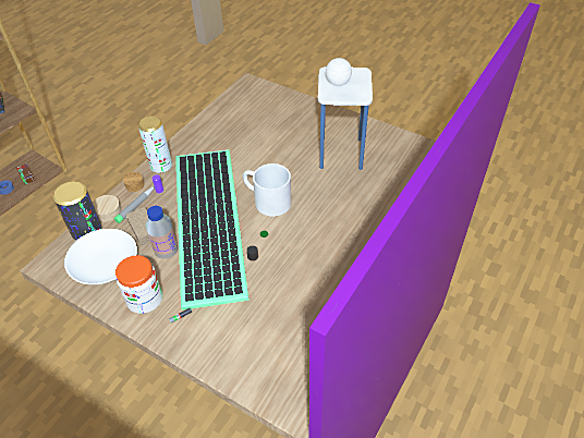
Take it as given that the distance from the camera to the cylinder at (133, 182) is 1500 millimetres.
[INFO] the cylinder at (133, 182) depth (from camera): 1500 millimetres
